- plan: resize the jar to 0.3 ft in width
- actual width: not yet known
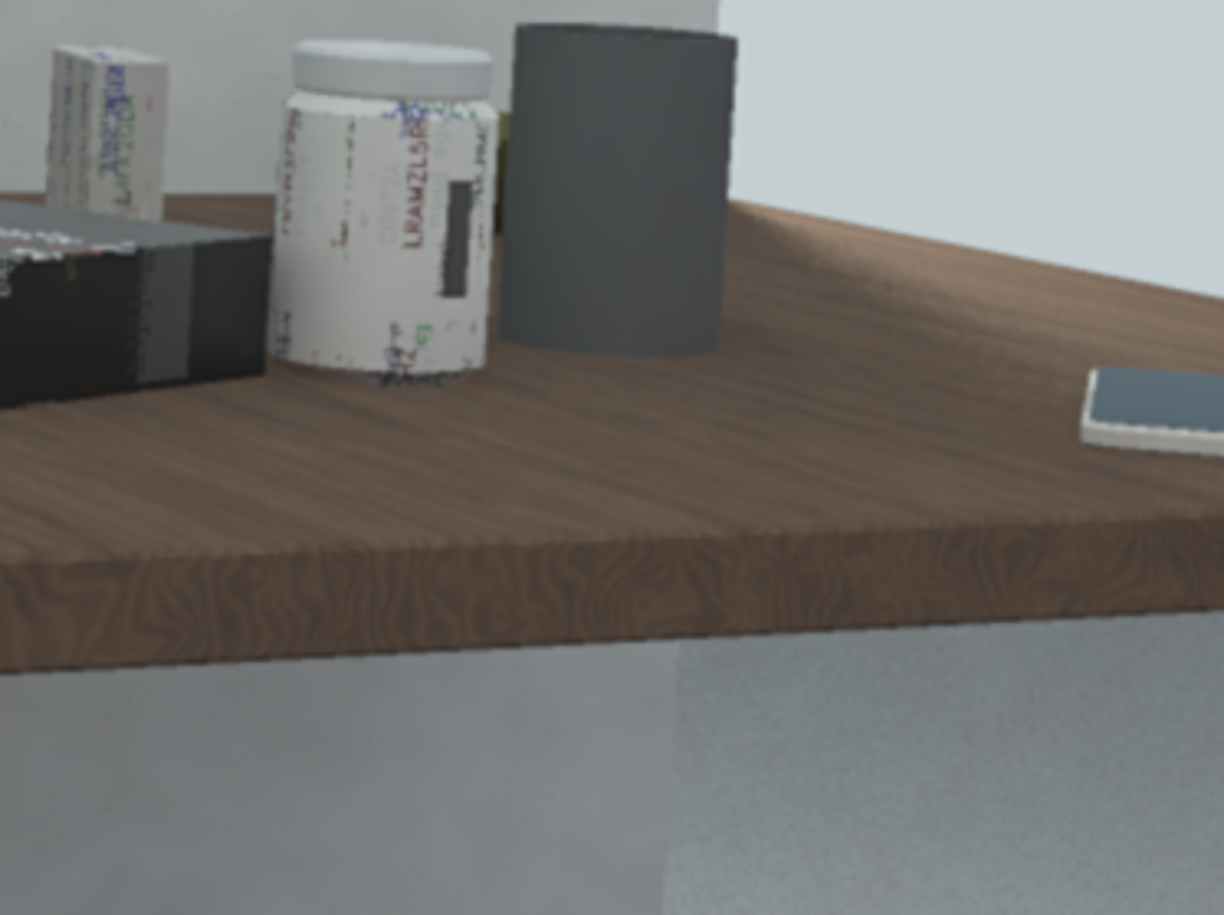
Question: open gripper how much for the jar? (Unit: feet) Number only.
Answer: 0.2

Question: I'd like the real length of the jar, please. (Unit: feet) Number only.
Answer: 0.4

